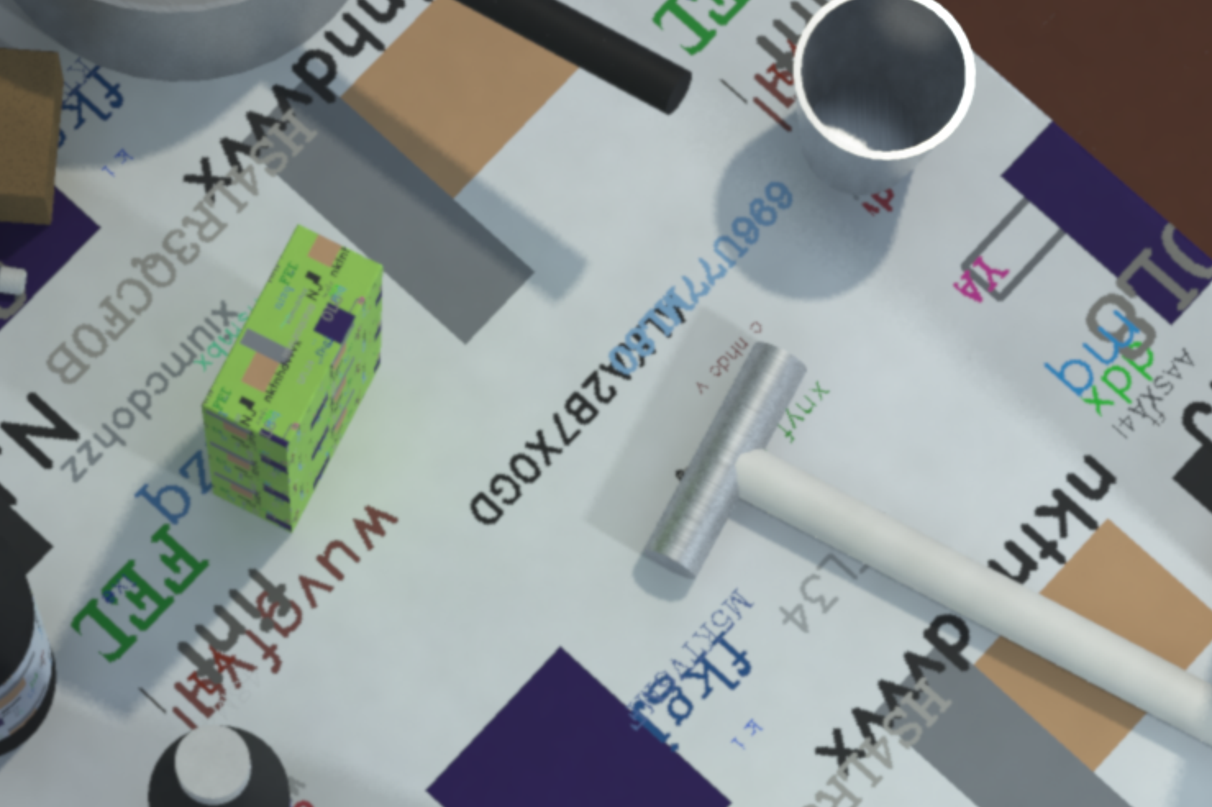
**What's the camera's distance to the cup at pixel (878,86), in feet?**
Depth: 7.3 feet.

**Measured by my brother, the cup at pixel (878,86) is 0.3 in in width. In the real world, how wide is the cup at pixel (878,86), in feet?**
About 0.3 feet, going by the photo. Is 0.3 in a typo?

